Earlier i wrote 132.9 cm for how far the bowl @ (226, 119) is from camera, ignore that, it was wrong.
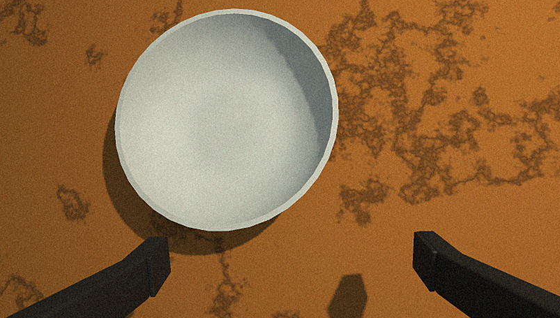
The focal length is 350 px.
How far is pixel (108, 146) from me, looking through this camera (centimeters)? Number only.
23.1
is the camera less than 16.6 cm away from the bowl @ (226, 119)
no
